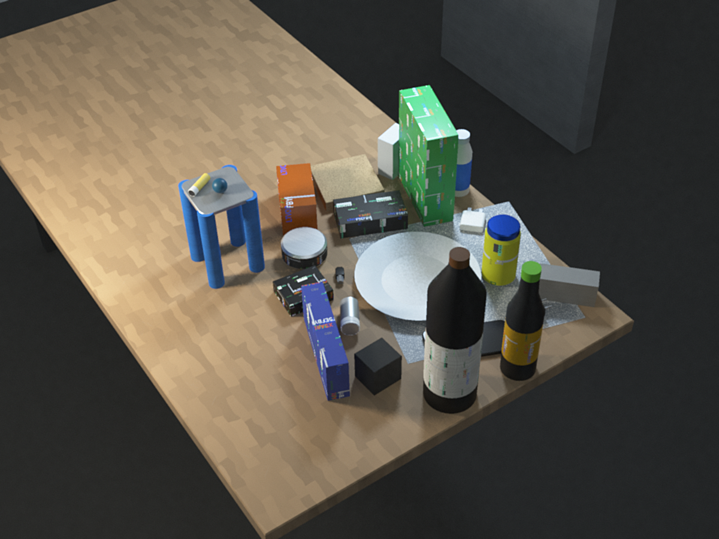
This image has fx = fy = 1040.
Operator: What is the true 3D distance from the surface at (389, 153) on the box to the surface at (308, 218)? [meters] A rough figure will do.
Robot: 0.2 m
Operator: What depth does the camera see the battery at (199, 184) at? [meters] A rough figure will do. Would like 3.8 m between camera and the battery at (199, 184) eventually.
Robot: 1.8 m
